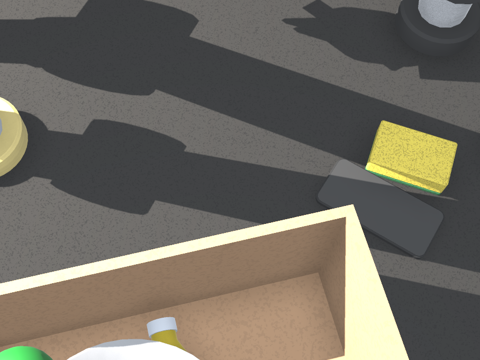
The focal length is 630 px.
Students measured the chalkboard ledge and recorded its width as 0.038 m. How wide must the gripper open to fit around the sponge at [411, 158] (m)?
0.066
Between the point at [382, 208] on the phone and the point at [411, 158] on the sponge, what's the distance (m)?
0.069
